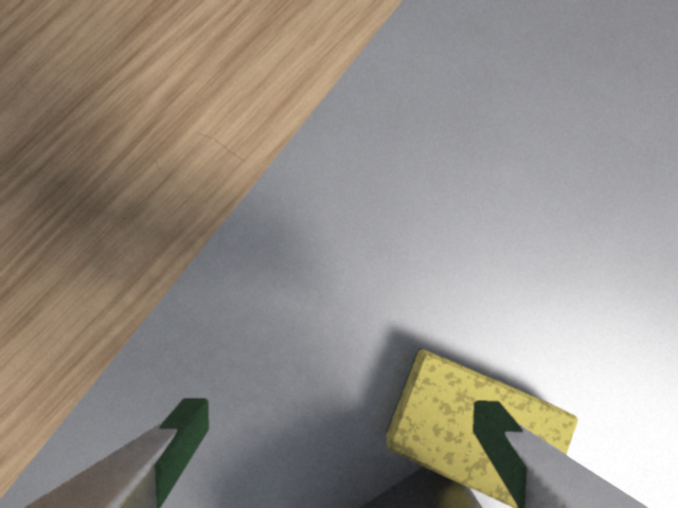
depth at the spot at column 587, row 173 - 259 mm
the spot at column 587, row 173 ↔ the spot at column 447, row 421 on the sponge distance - 177 mm
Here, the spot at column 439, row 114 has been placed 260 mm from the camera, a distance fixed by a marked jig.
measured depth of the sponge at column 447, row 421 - 206 mm
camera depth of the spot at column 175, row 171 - 270 mm
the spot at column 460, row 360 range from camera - 236 mm
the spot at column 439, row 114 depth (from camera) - 260 mm
